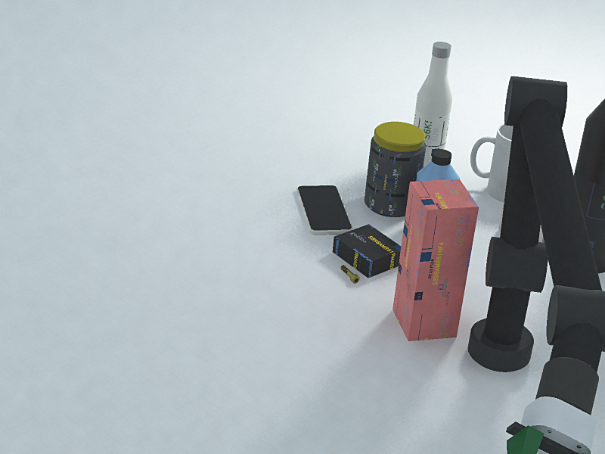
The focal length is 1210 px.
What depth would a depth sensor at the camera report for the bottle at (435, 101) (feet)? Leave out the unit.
6.6
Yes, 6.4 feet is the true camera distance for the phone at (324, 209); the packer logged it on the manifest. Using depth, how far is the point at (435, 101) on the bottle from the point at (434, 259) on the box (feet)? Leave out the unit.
1.6
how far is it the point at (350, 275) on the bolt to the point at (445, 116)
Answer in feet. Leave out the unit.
1.3
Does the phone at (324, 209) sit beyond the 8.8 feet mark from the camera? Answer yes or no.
No
